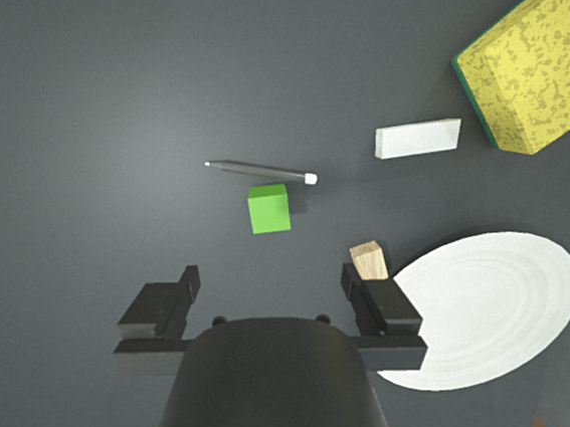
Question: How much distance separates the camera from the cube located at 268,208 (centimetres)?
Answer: Somewhere near 21.6 centimetres.

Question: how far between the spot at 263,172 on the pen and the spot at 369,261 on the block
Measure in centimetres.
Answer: About 15 centimetres.

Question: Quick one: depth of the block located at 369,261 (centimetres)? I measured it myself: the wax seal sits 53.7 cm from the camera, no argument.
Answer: Depth: 26.8 centimetres.

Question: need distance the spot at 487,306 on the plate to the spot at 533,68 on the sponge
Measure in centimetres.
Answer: My estimate is 27.7 centimetres.

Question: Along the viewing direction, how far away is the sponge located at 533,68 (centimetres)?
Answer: I'd estimate 18.7 centimetres.

